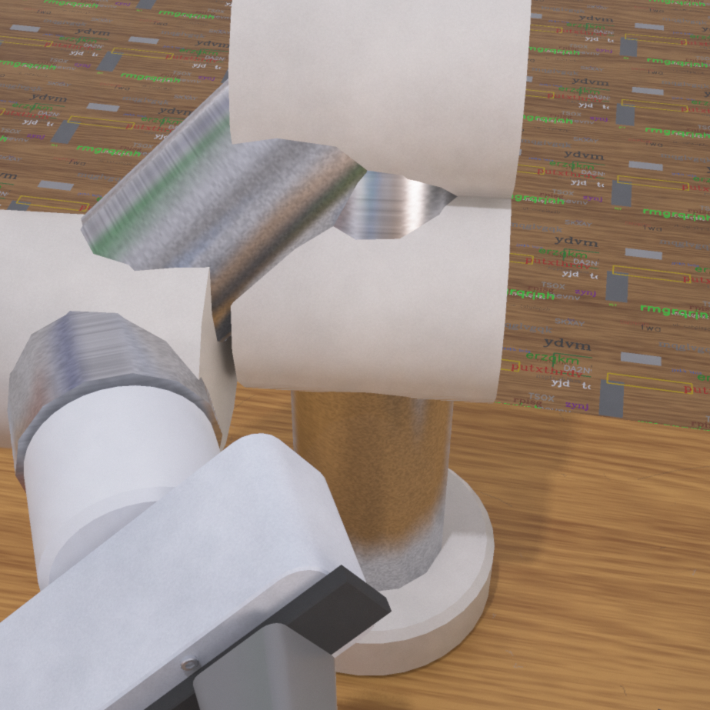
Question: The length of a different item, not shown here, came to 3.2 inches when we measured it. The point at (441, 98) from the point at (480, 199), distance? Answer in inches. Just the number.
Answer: 2.1

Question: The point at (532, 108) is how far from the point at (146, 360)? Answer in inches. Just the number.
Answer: 69.4

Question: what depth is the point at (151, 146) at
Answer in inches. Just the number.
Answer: 79.1

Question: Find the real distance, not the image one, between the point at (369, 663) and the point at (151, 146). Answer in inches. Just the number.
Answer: 60.8

